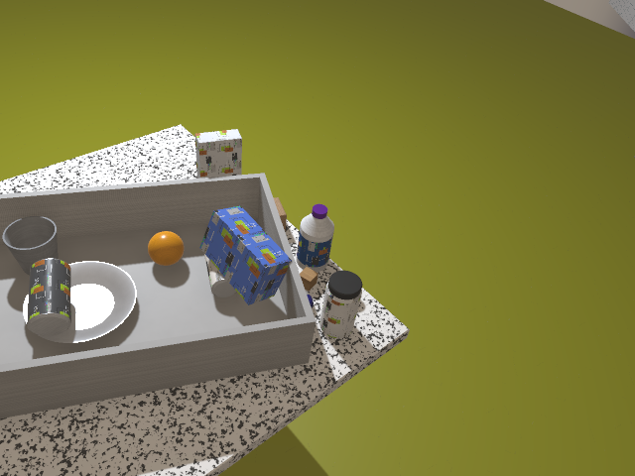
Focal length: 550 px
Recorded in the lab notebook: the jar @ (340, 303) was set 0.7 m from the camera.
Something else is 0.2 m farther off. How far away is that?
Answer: 0.9 m
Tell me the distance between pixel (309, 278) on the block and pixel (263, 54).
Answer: about 2.025 m
